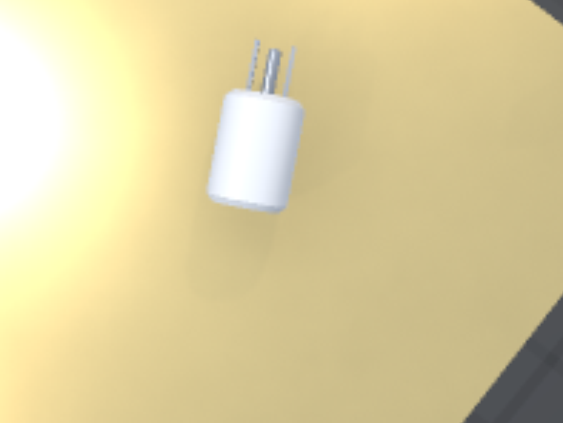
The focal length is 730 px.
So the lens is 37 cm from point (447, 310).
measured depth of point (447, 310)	37 cm.
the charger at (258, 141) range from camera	31.8 cm.
